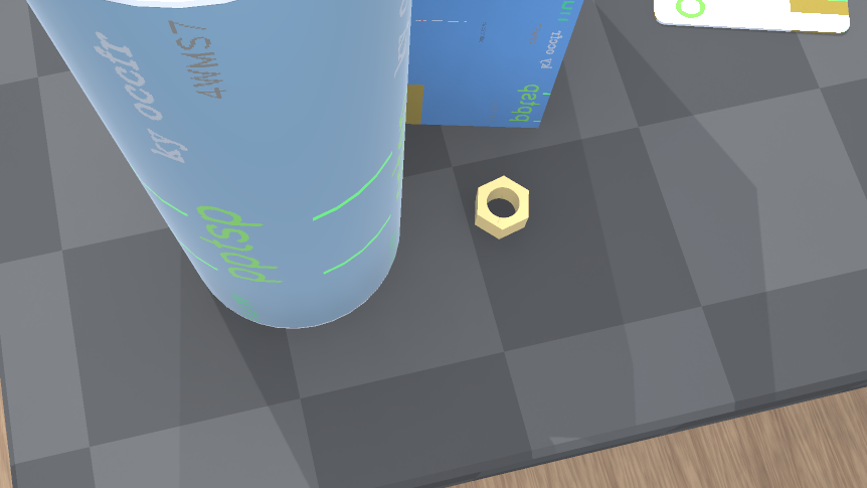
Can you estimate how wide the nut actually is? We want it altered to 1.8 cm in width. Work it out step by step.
Distance from the camera ≈ 21.5 cm
Edge pixels: (475, 207), (528, 207)
Apparent span = 528 - 475 = 53 px
Focal length ≈ 850 px
Physical span = distance from the camera · apparent span / focal length = 21.5 · 53 / 850 = 1.3 cm
